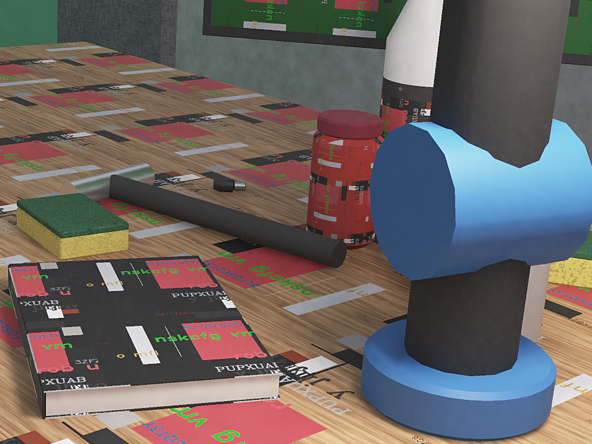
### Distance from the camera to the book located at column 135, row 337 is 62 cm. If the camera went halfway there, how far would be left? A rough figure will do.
That comes to 31 cm.

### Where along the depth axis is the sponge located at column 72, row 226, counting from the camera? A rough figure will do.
That's 77 cm.

